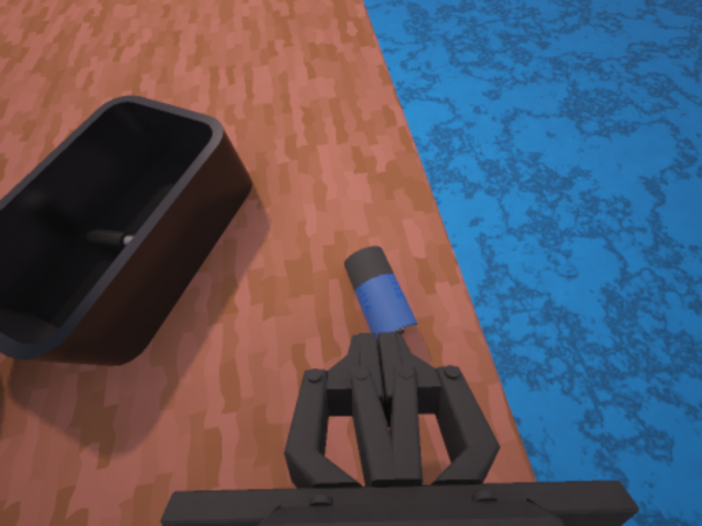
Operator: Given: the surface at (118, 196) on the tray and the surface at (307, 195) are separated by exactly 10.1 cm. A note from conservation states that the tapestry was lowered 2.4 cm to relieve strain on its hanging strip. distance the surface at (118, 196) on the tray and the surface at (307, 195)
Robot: Straight line: 10.1 cm.
